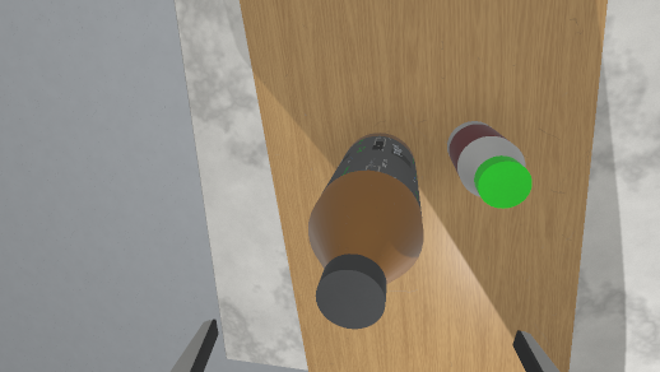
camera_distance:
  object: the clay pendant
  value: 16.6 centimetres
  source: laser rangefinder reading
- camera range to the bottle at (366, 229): 17.3 centimetres
